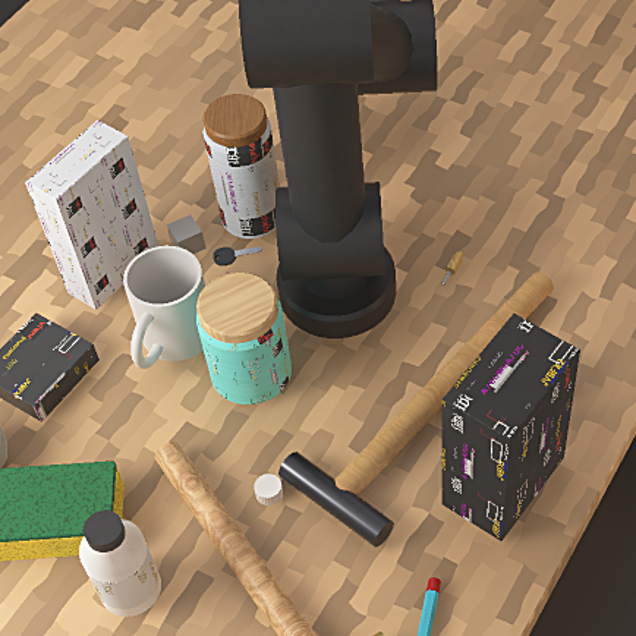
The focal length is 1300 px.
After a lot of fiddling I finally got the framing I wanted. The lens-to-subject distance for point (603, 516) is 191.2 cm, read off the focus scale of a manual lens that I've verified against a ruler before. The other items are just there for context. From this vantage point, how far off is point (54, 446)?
116.5 cm

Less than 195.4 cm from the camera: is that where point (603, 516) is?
Yes

